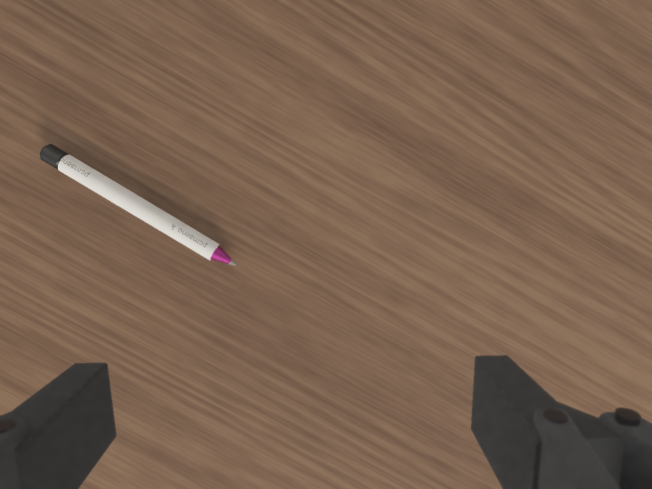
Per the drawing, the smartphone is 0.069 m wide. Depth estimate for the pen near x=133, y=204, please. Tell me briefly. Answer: Seen from the camera, the pen near x=133, y=204 lies at a depth of 0.208 m.
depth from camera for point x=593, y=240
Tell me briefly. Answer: Point x=593, y=240 sits 0.224 m from the camera.
